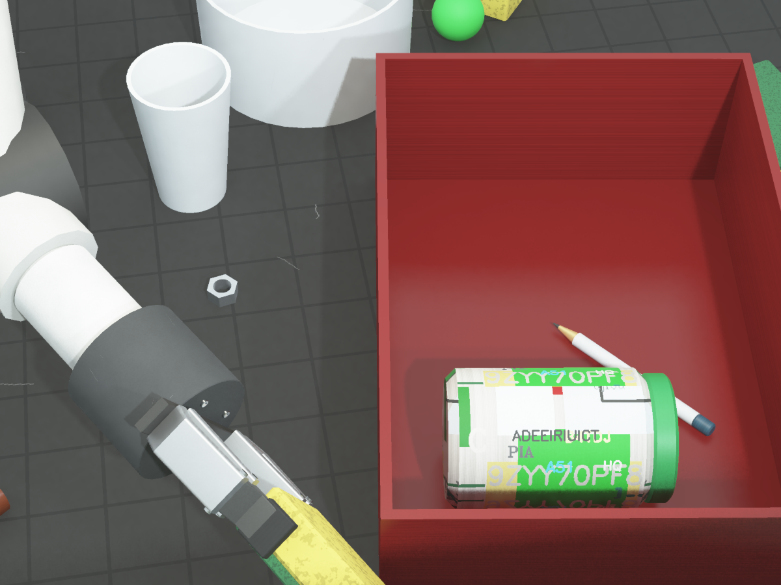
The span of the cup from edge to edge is 6.2 centimetres.
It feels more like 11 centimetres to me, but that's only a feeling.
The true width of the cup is 6.2 centimetres.
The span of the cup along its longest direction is 12.3 centimetres.
